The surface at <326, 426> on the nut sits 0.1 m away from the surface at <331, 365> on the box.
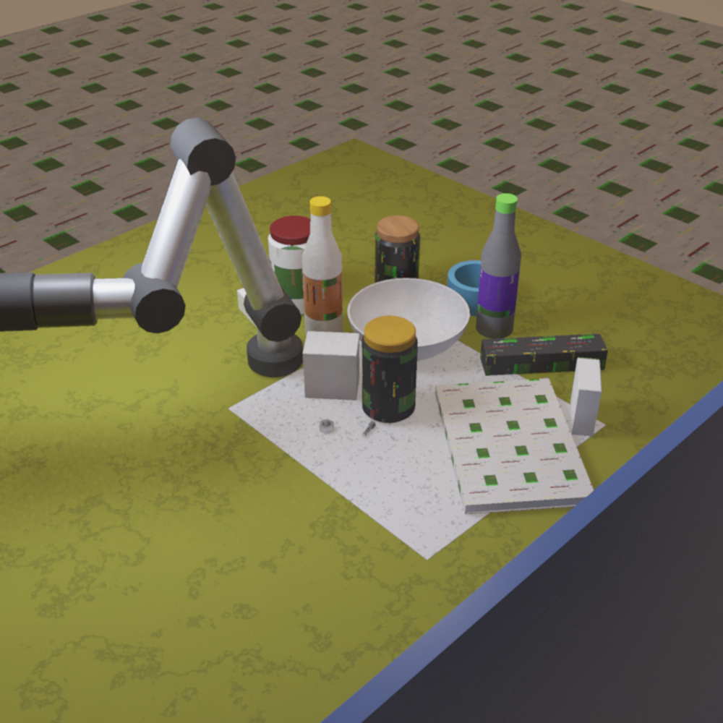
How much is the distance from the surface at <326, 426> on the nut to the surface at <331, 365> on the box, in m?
0.1 m.
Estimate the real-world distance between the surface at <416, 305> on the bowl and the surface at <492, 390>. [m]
About 0.27 m.
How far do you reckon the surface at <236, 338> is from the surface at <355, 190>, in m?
About 0.62 m.
